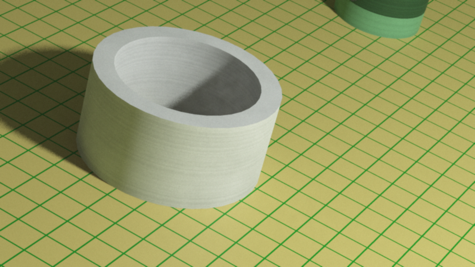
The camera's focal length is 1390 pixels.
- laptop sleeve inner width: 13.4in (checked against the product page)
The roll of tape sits 26.1in from the camera.
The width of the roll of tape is 3.7in.
